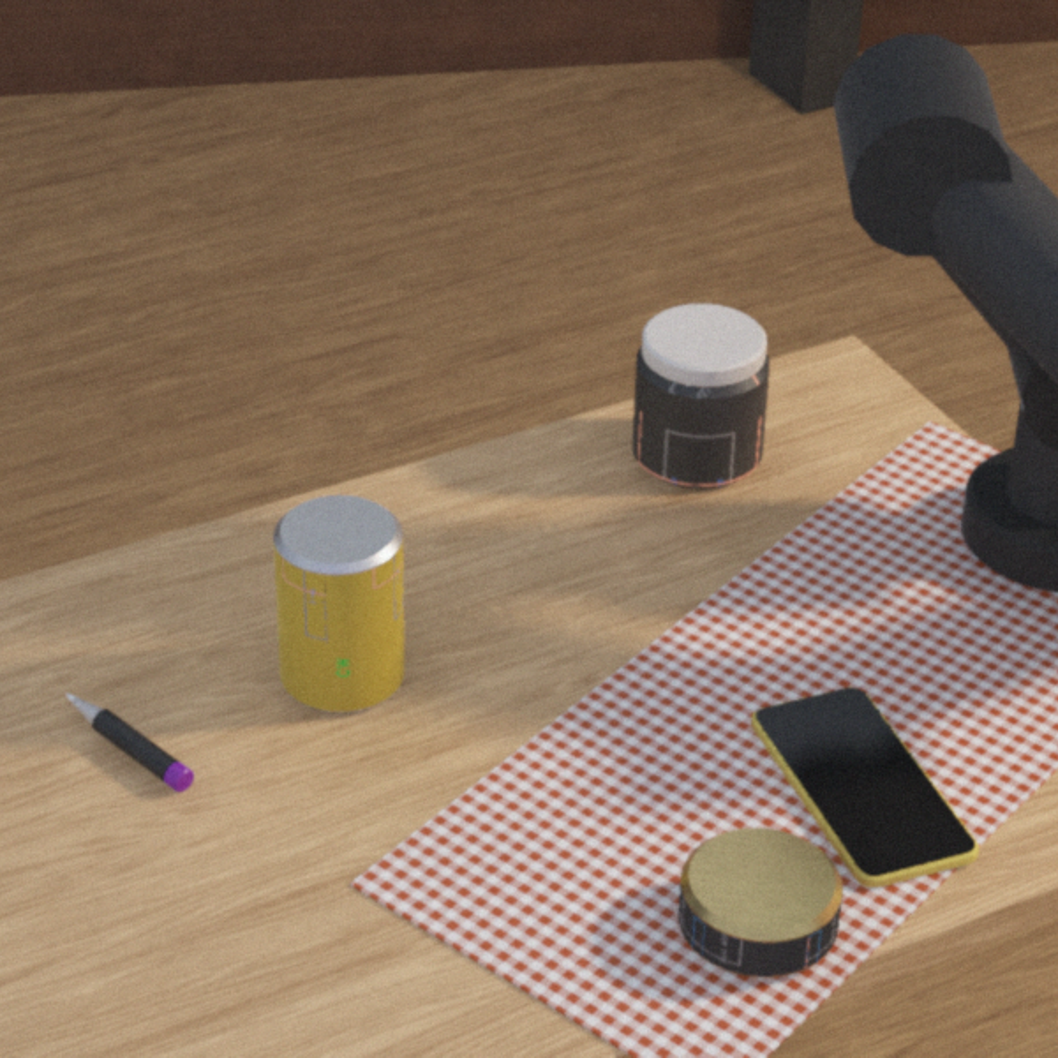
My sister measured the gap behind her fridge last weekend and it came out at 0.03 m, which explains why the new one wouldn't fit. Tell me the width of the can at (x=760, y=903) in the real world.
0.08 m.
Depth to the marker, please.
1.57 m.
